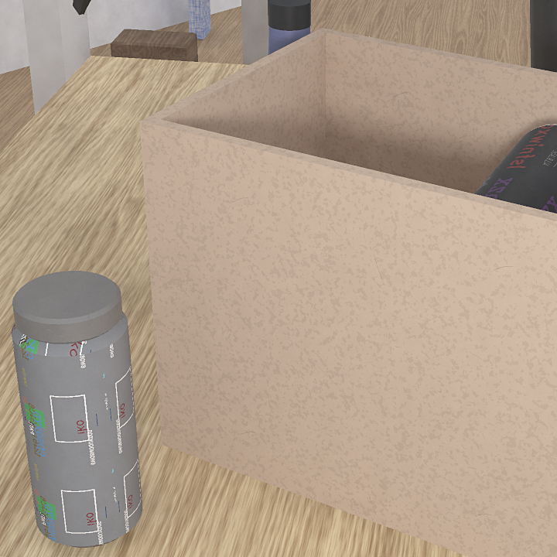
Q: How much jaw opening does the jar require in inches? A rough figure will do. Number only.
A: 2
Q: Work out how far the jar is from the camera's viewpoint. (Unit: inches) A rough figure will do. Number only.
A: 27
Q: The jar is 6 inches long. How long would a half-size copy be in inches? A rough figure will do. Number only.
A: 3
